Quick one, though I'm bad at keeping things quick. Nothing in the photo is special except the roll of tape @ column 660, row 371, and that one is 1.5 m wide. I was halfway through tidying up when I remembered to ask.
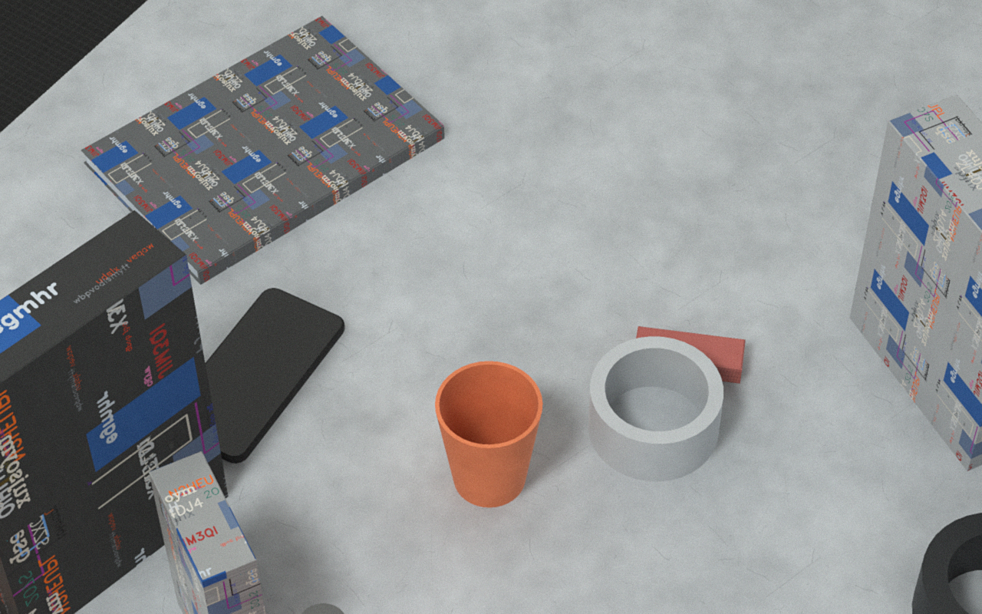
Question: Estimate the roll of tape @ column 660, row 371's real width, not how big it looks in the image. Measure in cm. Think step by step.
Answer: 1.5 m can't be right, so I'll go by the picture.
Distance from the camera ≈ 161.8 cm
Edges: (589, 405), (720, 412)
Span in pixels = √((720 - 589)² + (412 - 405)²) = 131 px
Focal length ≈ 2230 px
Physical span = distance from the camera × span in pixels / focal length = 161.8 × 131 / 2230 = 9.5 cm
